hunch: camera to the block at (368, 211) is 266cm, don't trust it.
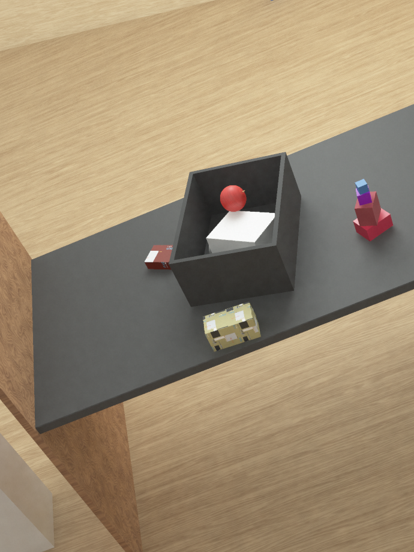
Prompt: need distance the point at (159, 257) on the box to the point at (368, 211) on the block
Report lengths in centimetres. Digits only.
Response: 65

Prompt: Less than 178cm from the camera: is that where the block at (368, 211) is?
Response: nope

